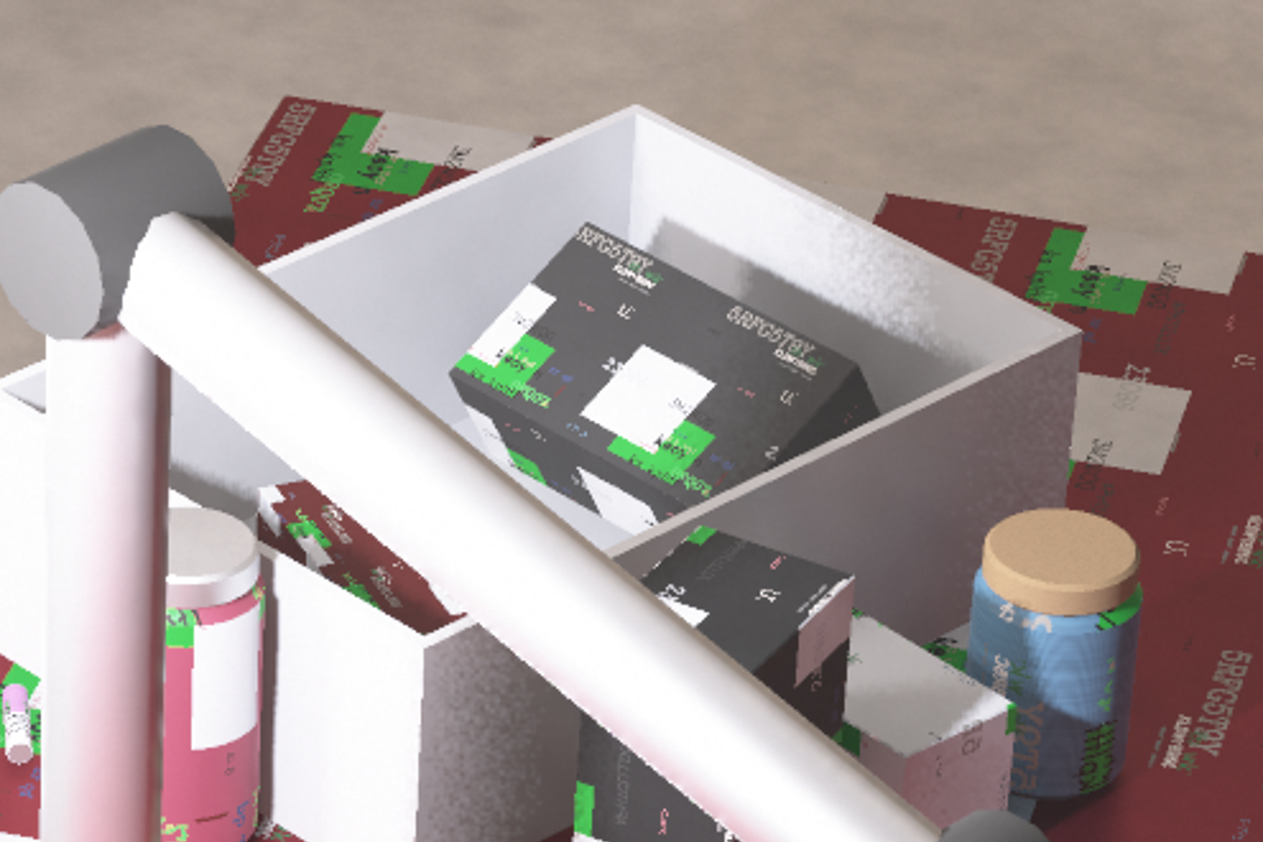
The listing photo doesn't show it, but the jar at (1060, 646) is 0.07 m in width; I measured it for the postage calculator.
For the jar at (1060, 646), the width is 0.07 m.
